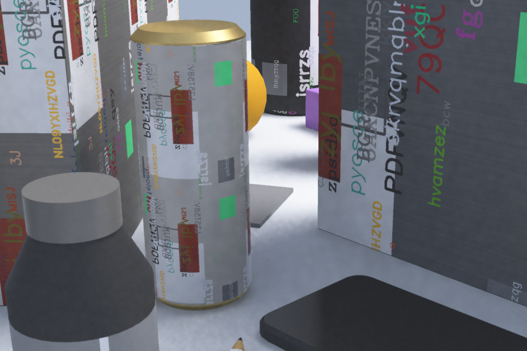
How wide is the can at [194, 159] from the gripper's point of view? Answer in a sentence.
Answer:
The true width of the can at [194, 159] is 2 in.
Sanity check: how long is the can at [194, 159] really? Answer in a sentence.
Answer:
Along its longest axis, the can at [194, 159] measures 5.4 in.
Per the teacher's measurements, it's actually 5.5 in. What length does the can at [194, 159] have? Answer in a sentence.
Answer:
Along its longest axis, the can at [194, 159] measures 5.5 in.
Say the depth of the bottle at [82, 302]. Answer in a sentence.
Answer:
The distance from the camera to the bottle at [82, 302] is 9.6 in.
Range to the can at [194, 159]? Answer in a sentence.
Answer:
The can at [194, 159] has a depth from the camera of 14.5 in.
